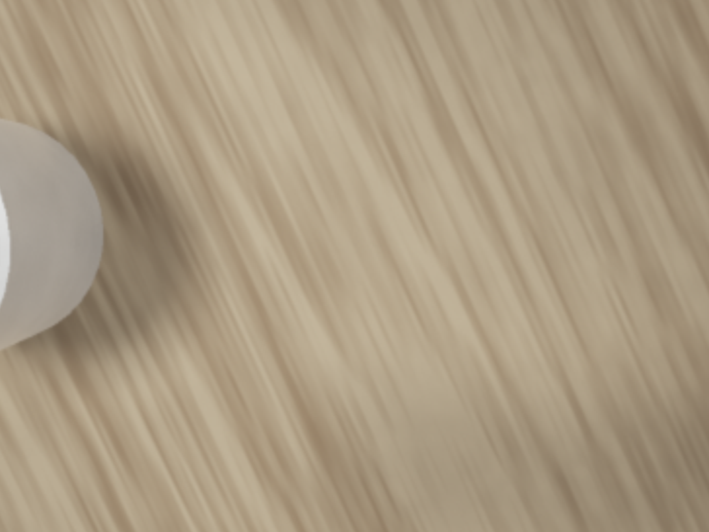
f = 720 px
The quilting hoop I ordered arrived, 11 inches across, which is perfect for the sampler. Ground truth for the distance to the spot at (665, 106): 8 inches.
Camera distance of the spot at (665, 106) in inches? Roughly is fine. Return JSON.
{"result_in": 8}
